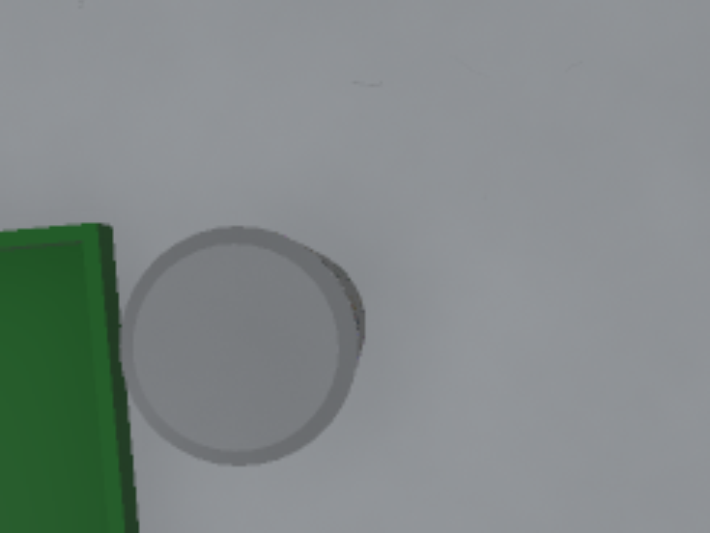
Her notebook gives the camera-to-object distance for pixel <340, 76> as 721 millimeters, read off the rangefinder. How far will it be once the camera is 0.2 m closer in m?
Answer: 0.521 m
